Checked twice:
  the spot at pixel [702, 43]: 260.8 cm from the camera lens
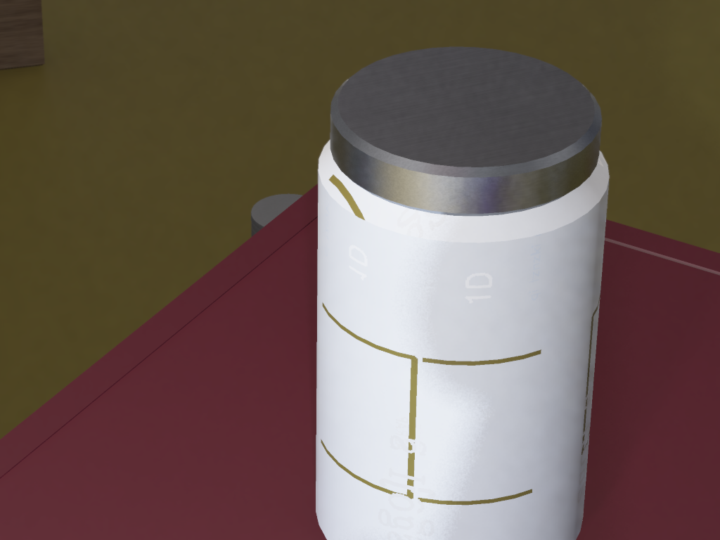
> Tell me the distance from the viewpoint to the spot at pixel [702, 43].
260.8 cm from the camera.
